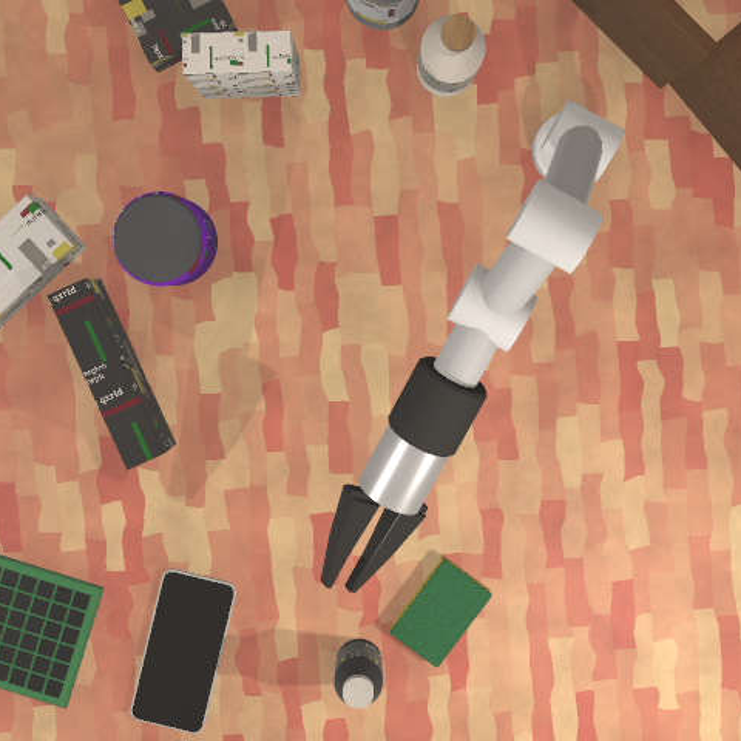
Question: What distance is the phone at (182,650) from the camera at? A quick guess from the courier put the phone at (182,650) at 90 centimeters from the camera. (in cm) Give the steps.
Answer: Actual size: about 7.6 cm
Edge pixels: (147, 642), (219, 659)
Size in pixels = sqrt((219 - 147)^2 + (659 - 642)^2) = 74 px
Focal length: about 1620 px
Distance from the camera = focal length * actual size / size in pixels = 1620 * 7.6 / 74 = 166.4 cm
